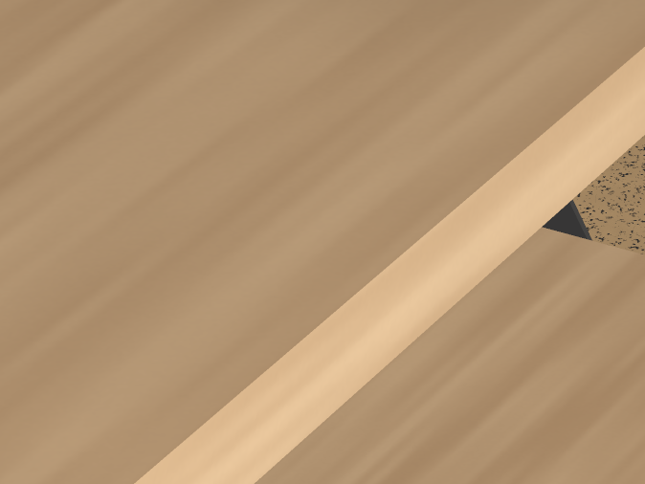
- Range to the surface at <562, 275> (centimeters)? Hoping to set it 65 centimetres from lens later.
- 70.7 centimetres
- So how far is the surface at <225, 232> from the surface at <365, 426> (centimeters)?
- 26.8 centimetres
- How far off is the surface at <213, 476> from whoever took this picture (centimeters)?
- 36.9 centimetres
